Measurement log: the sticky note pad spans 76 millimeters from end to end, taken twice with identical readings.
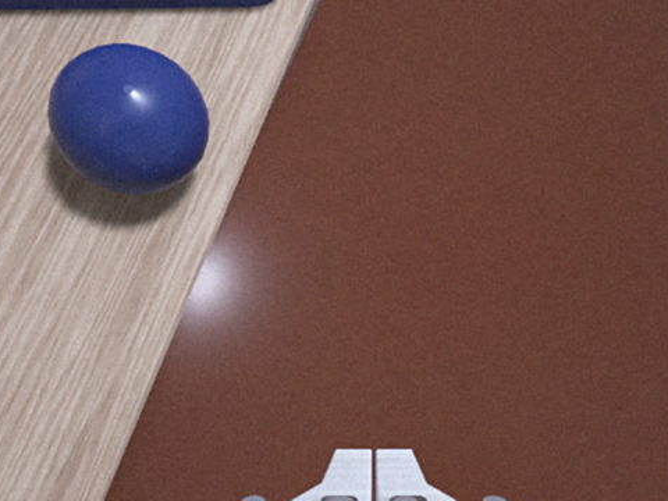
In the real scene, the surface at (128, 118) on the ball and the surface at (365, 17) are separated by 1318 millimeters, point to point.
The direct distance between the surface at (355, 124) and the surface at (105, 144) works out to 1158 millimeters.
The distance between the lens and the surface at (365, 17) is 1348 millimeters.
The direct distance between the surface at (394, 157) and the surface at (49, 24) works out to 1131 millimeters.
